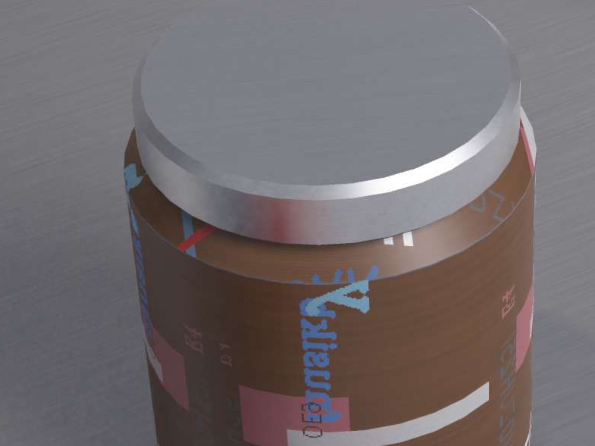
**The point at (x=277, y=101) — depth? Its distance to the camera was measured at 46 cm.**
From what you told me, 46 cm.

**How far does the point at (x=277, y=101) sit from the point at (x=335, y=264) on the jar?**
I get 3.8 cm.

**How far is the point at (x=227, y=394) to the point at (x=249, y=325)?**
I get 2.3 cm.

